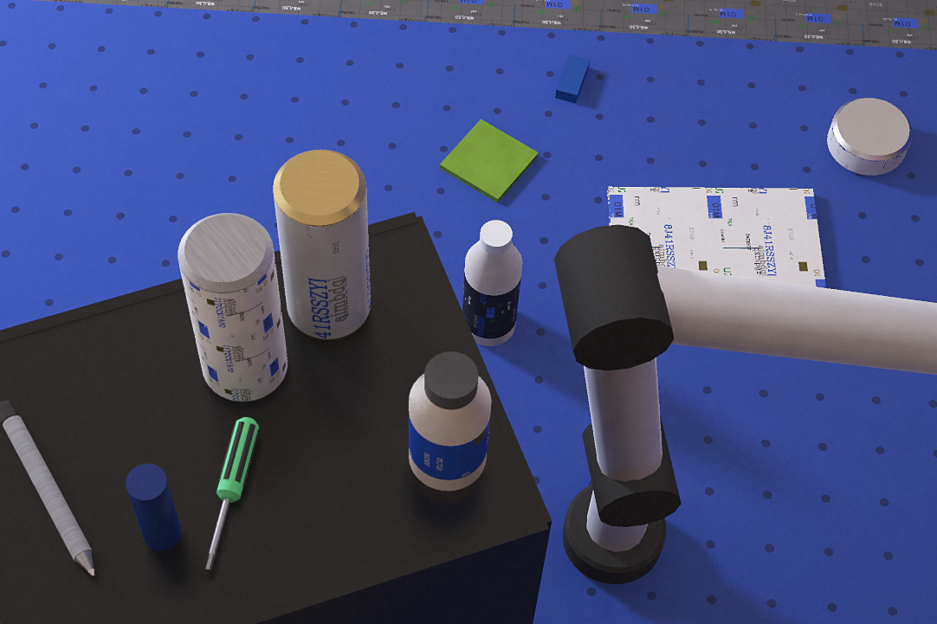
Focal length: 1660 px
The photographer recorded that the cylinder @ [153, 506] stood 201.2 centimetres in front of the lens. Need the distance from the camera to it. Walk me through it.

Depth ≈ 201.2 cm (given)
No estimate is needed, so the answer is 201.2 cm.
